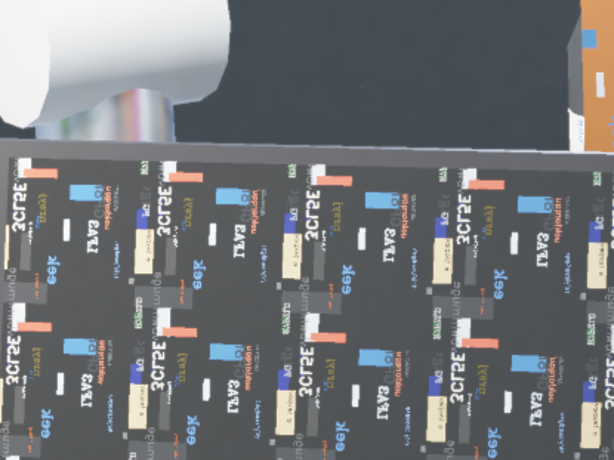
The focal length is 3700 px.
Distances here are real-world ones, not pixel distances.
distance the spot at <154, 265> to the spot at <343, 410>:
0.1 m
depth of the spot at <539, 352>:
1.6 m
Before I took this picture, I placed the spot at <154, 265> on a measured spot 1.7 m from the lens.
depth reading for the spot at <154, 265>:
1.7 m
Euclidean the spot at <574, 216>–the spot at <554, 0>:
3.9 m
